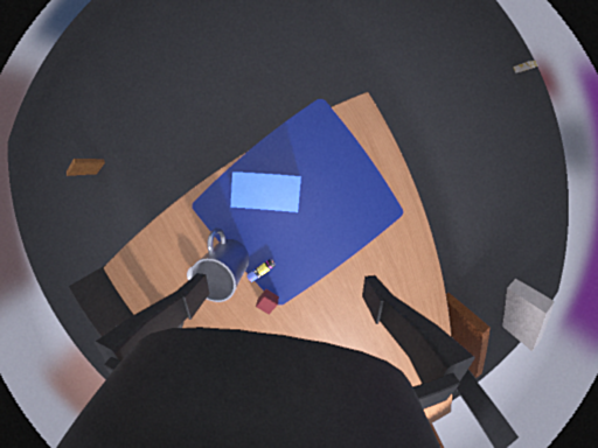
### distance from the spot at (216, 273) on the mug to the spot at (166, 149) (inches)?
47.8 inches.

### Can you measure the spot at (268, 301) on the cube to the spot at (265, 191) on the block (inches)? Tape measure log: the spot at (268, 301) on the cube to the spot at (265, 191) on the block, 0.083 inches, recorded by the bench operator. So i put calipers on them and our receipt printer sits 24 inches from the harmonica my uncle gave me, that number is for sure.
It looks closer to 8.9 inches, so I'd double-check that 0.083 inches.

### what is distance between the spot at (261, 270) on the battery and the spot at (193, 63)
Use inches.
60.2 inches.

